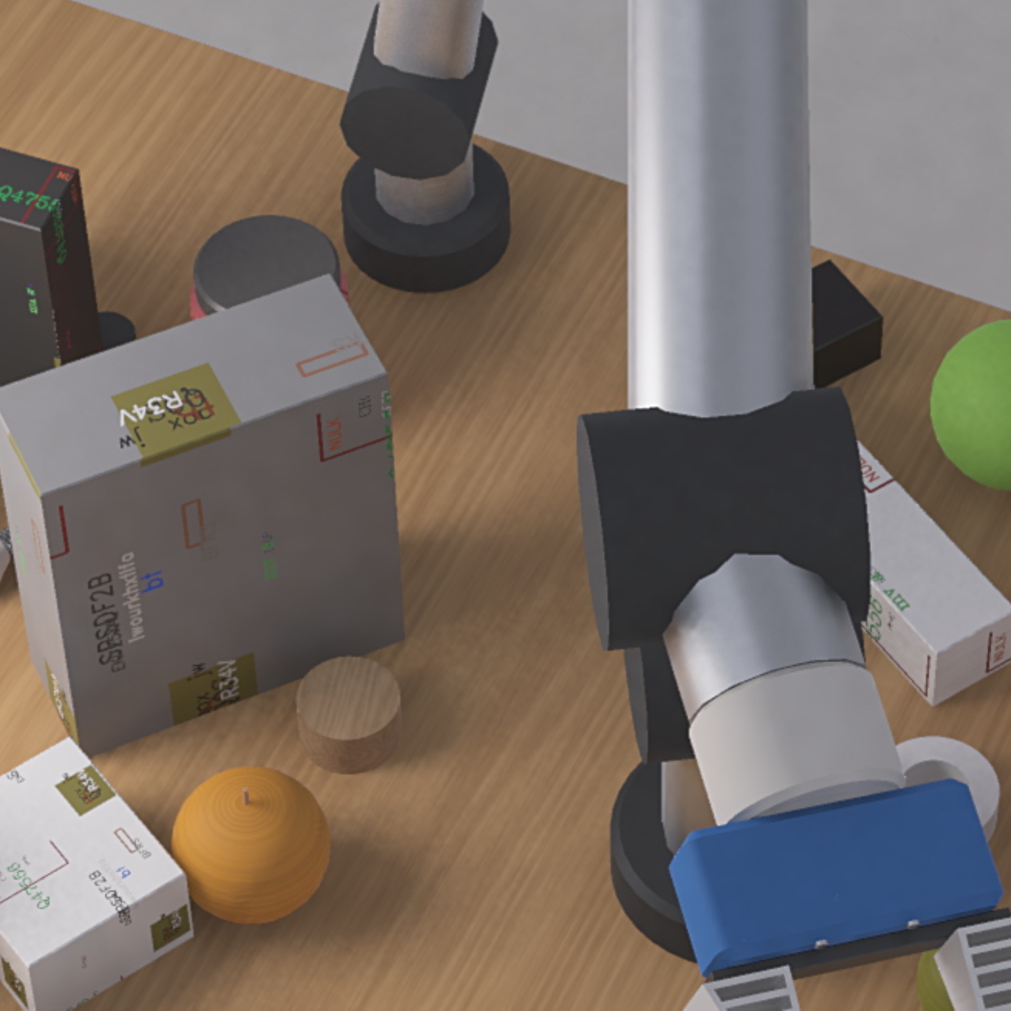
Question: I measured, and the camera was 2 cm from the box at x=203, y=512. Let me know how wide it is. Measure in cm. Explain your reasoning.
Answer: 2 cm can't be right, so I'll go by the picture.
Depth: about 204.2 cm
Opposite edges: (19, 581), (393, 451)
Span in pixels = sqrt((393 - 19)^2 + (581 - 451)^2) = 396 px
Focal length: about 4610 px
True span = depth * span in pixels / focal length = 204.2 * 396 / 4610 = 17.5 cm
